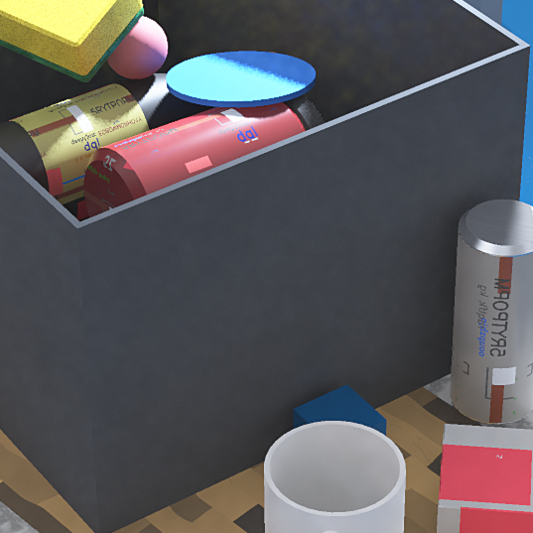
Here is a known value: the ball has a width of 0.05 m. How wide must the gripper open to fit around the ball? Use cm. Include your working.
Physical size ≈ 5.0 cm (given)
No estimate is needed, so the answer is 5.0 cm.
